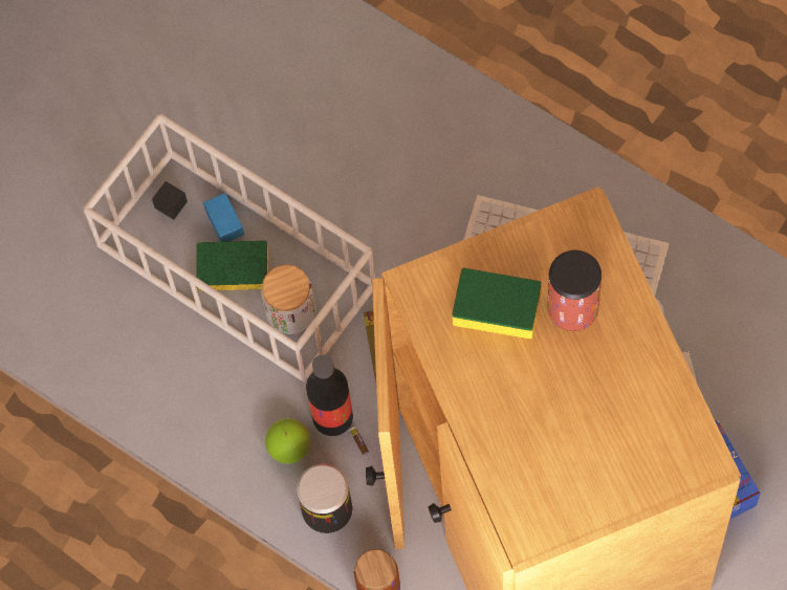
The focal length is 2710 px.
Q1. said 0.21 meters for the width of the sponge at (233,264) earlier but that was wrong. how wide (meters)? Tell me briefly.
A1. Close to 0.11 meters.

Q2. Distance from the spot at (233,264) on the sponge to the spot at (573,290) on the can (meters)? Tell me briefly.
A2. Just about 0.86 meters.

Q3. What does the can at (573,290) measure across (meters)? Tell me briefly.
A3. Around 0.07 meters, I'd say.

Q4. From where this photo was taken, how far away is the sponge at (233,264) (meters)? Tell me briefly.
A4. About 4.06 meters.

